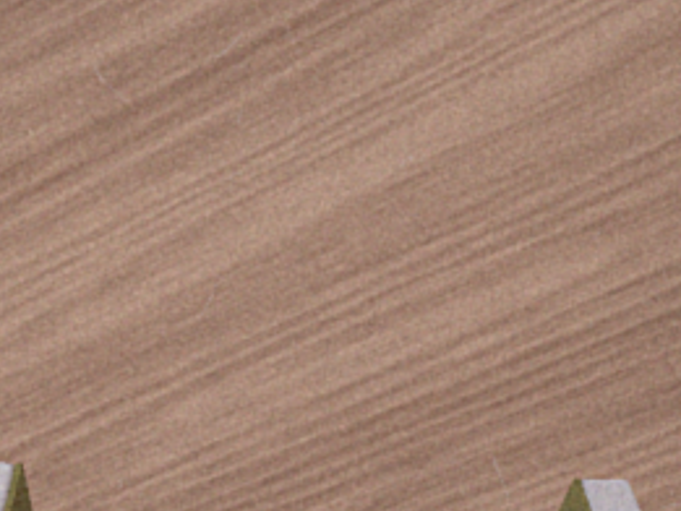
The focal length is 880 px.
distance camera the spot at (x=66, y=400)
19.8cm

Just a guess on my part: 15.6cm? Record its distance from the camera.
19.8cm

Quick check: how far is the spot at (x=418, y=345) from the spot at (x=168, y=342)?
5.6cm

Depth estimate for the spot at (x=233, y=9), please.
18.3cm

